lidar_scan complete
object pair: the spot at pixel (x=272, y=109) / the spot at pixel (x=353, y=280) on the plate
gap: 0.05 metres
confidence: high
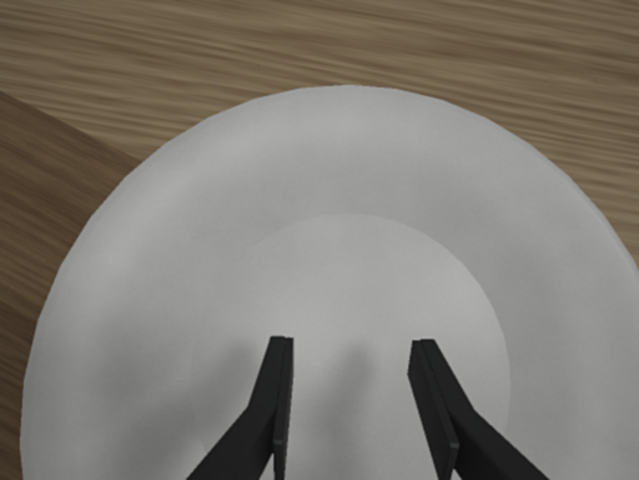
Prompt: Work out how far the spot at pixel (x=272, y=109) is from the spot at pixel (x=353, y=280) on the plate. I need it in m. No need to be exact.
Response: 0.05 metres.

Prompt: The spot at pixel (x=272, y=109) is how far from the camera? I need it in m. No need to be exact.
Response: 0.1 metres.

